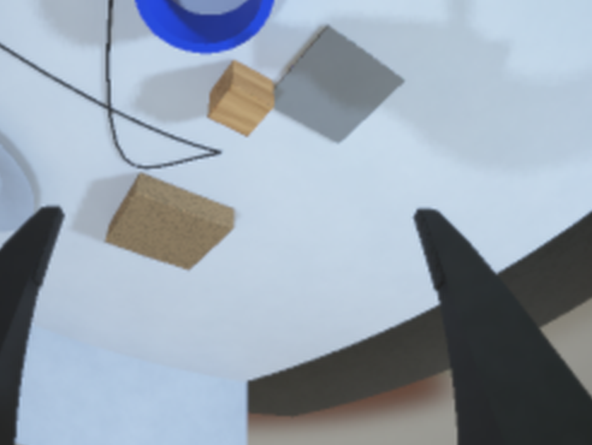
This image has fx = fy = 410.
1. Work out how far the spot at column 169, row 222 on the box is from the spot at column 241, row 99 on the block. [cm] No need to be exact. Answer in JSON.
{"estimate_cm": 19}
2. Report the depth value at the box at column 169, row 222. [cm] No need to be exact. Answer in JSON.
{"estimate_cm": 44}
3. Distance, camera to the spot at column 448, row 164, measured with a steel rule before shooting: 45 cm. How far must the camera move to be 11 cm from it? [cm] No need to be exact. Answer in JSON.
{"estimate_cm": 34}
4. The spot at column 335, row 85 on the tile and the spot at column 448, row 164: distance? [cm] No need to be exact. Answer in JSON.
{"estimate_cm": 19}
